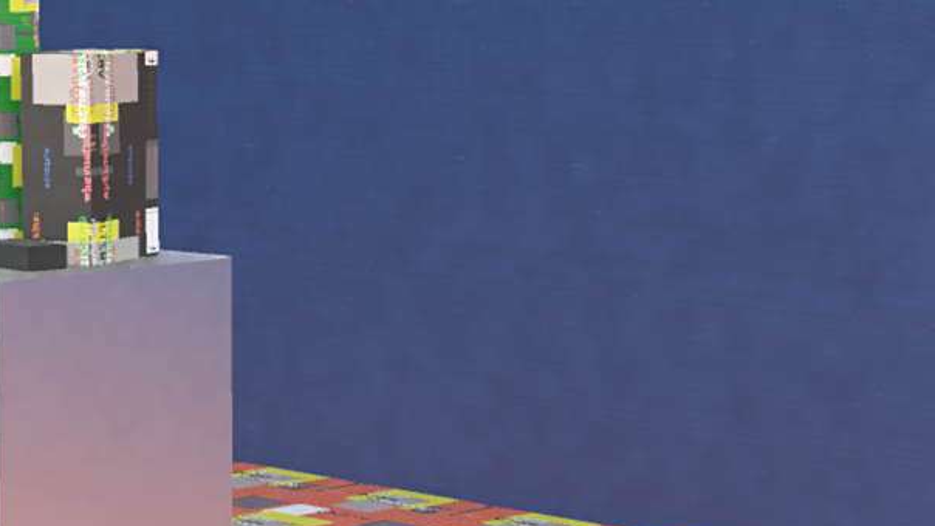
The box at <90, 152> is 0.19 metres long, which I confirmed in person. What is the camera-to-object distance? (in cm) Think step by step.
Real span = 19.0 cm (your figure)
Opposite edges: (89, 50), (89, 265)
Apparent span = 265 - 50 = 215 px
Focal length ~ 3060 px
Distance from the camera = focal length * real span / apparent span = 3060 * 19.0 / 215 = 270.4 cm
